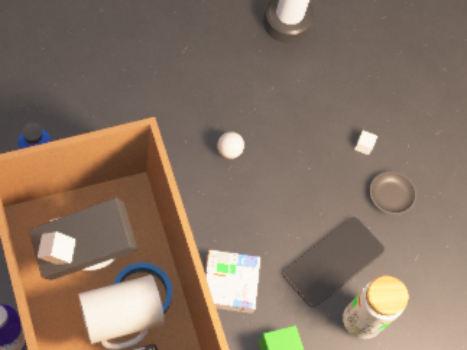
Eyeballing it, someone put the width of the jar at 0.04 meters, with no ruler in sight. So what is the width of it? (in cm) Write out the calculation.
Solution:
Distance from the camera ≈ 126.4 cm
Edge pixels: (360, 292), (389, 321)
Apparent size = √((389 - 360)² + (321 - 292)²) = 41 px
Focal length ≈ 890 px
Actual size = distance from the camera × apparent size / focal length = 126.4 × 41 / 890 = 5.8 cm
